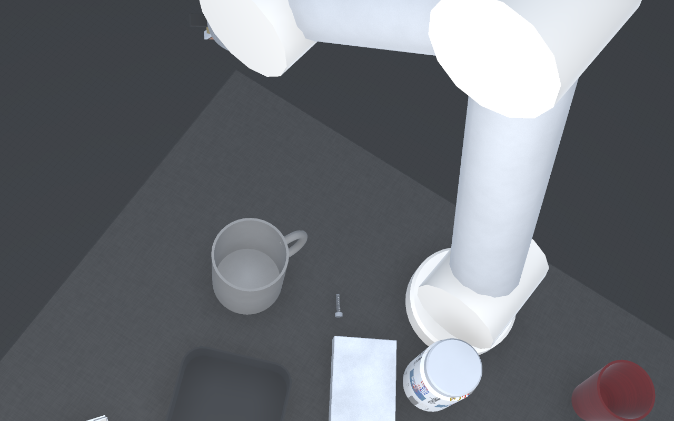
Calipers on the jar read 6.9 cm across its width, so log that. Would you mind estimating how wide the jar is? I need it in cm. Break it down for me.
Real size = 6.9 cm (as stated)
So the width is 6.9 cm.
